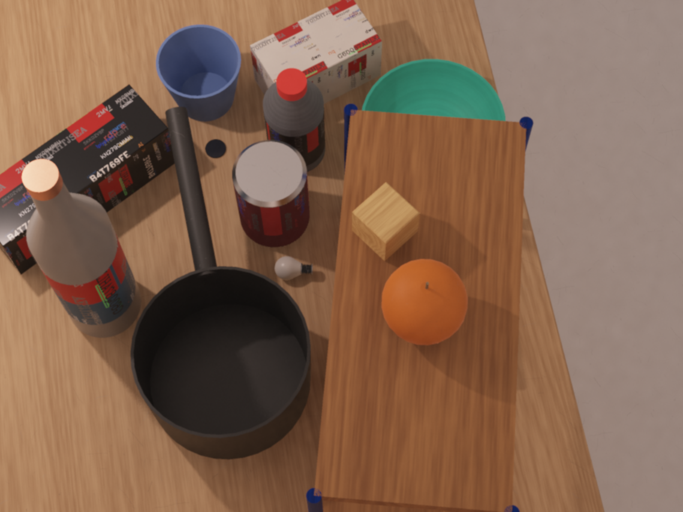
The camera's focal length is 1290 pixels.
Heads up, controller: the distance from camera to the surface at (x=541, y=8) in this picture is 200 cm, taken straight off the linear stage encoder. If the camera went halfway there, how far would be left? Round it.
Going by the figure you gave, it's 100 cm.
